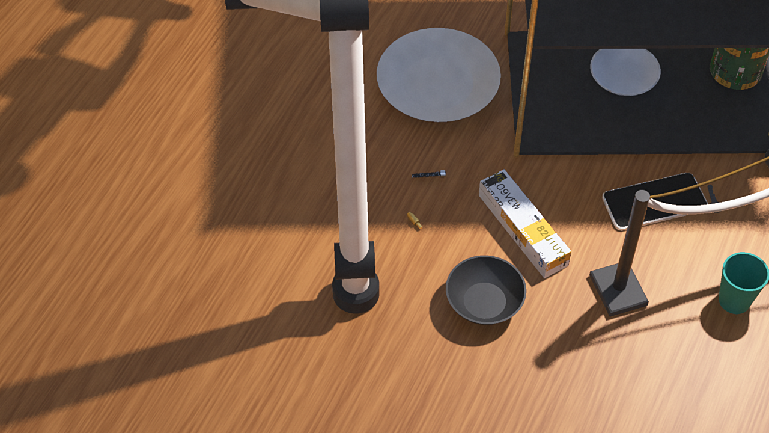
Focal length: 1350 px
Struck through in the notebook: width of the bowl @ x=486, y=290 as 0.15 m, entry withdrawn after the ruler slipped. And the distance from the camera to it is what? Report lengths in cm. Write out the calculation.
Actual span ≈ 11.7 cm
Opposite edges: (446, 290), (525, 290)
Apparent span = 525 − 446 = 79 px
Distance = focal length × actual span ÷ apparent span = 1350 × 11.7 ÷ 79 = 199.9 cm
